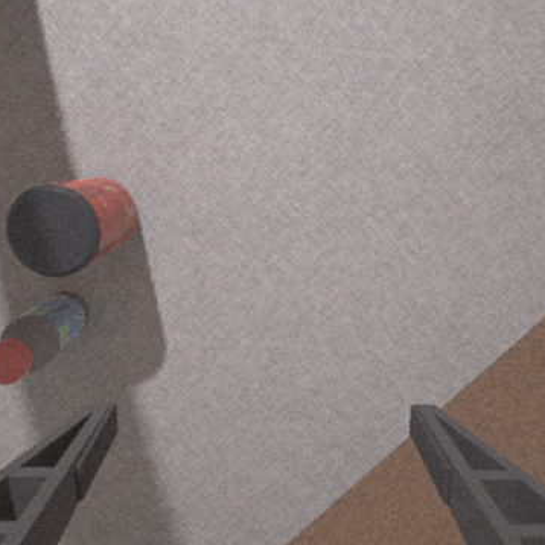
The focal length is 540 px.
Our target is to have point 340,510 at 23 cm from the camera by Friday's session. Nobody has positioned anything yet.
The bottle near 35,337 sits 41 cm from the camera.
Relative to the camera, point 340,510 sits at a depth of 146 cm.
